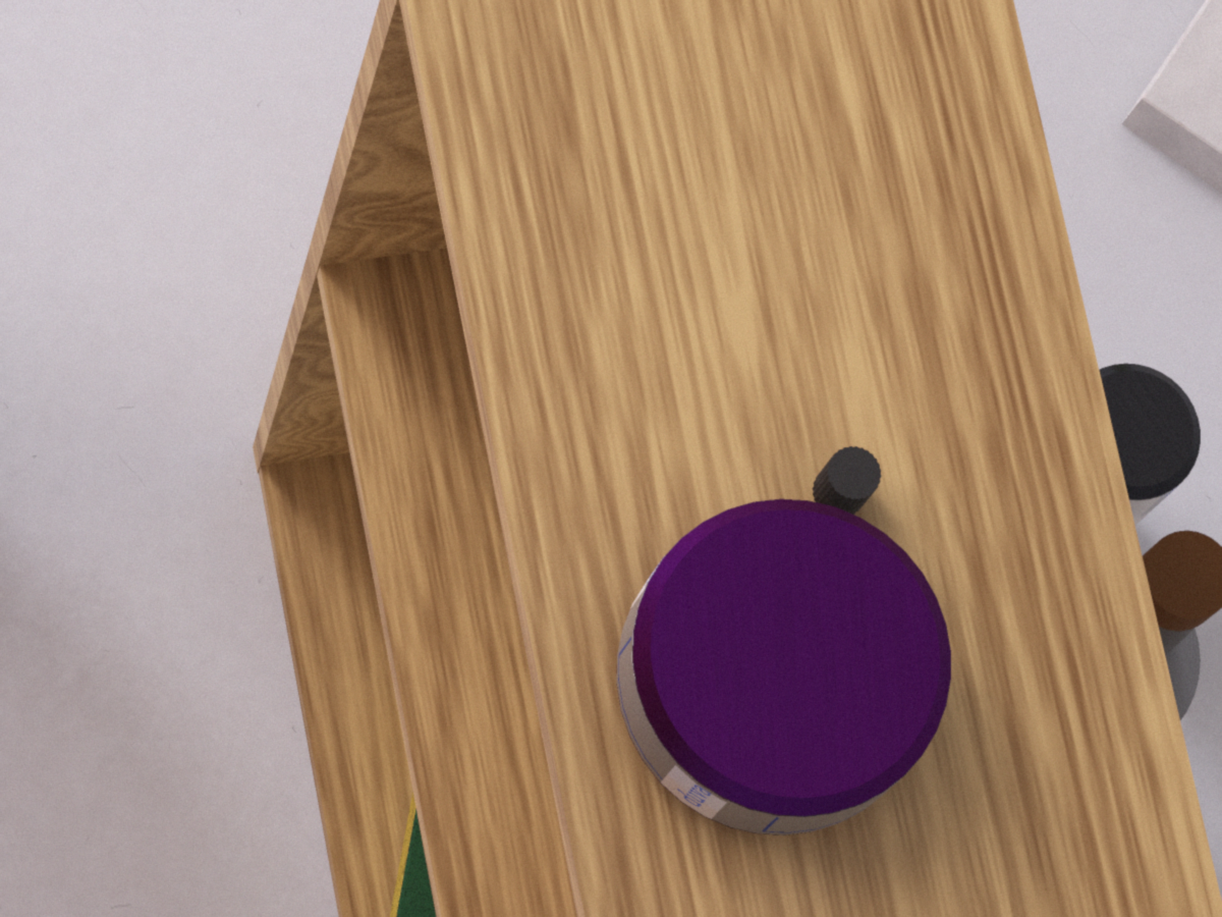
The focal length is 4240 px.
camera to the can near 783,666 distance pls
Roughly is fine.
110 cm
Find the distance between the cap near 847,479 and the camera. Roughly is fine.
114 cm
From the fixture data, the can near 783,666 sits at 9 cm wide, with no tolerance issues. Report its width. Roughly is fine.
9 cm
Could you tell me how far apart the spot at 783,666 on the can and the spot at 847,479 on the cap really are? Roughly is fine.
7 cm
